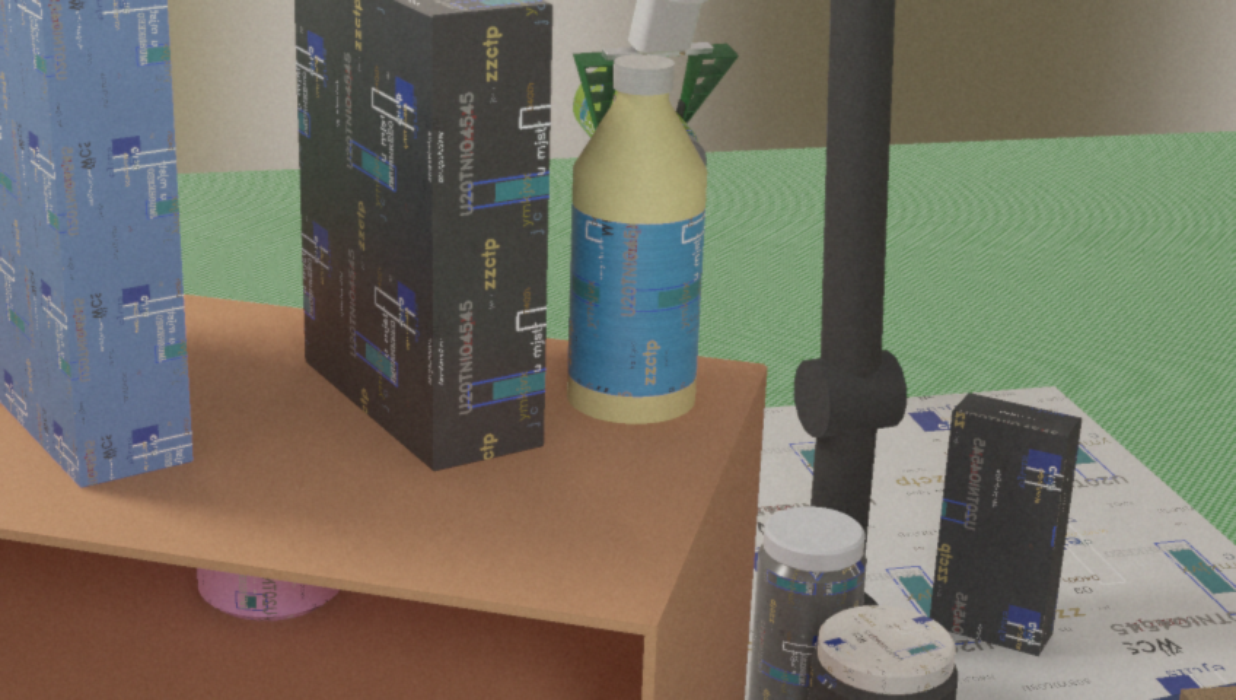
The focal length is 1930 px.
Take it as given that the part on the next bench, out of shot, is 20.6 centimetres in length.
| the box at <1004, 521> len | 17.3 centimetres |
